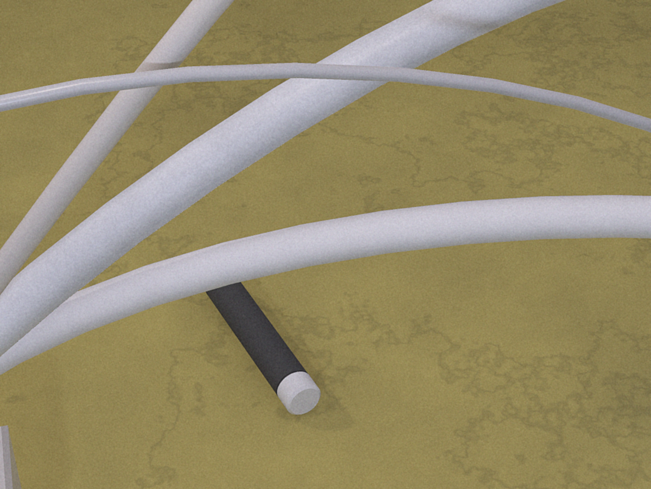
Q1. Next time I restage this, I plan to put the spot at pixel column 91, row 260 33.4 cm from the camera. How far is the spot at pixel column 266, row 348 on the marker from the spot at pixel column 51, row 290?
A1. ~16 cm.

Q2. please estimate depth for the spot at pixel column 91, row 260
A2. ~35.4 cm.

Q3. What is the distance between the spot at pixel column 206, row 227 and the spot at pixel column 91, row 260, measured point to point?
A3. ~23.4 cm.

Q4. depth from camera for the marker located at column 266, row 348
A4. ~50.5 cm.

